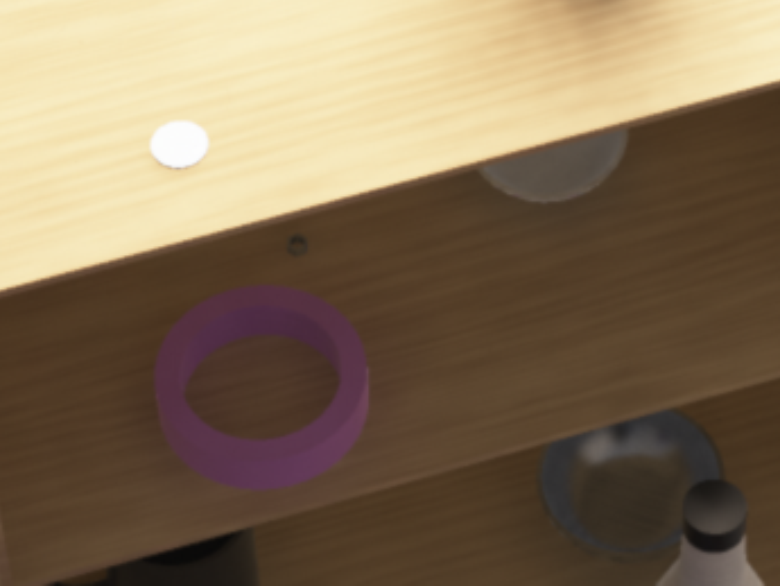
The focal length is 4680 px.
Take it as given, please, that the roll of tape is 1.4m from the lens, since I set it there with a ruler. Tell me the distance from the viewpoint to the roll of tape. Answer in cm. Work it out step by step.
Depth = 140.0 cm (given)
No estimate is needed, so the answer is 140.0 cm.
